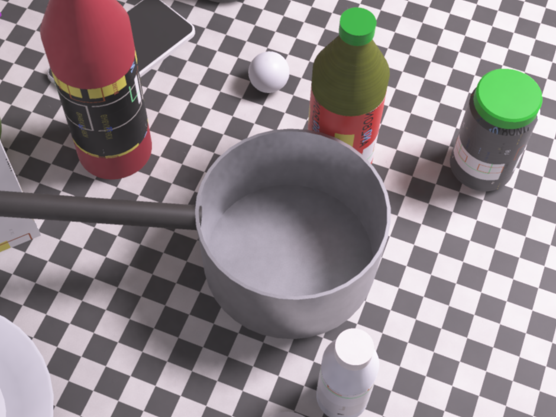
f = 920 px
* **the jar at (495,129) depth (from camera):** 83.1 centimetres
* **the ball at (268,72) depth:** 94.4 centimetres
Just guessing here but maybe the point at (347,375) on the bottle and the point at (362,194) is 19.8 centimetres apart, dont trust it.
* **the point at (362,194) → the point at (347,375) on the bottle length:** 20.3 centimetres
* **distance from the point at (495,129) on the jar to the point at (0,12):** 56.3 centimetres
